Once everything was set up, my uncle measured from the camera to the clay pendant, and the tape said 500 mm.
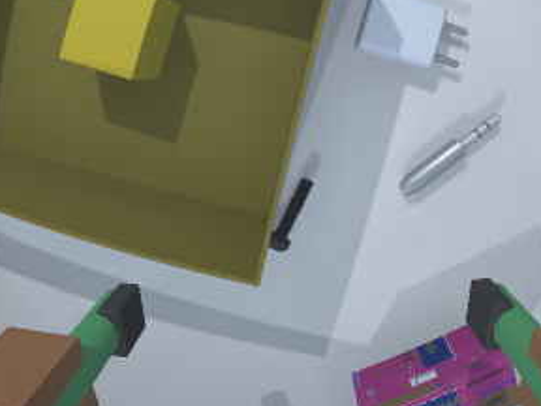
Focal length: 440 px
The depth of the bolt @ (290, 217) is 242 mm.
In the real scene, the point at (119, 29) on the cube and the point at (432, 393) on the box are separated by 258 mm, point to point.
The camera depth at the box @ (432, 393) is 228 mm.
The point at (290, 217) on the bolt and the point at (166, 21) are 124 mm apart.
